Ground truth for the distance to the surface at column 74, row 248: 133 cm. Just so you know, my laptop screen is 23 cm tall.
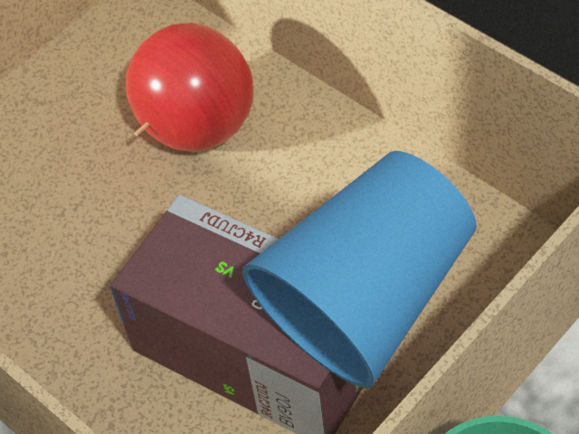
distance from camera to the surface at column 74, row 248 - 133 cm
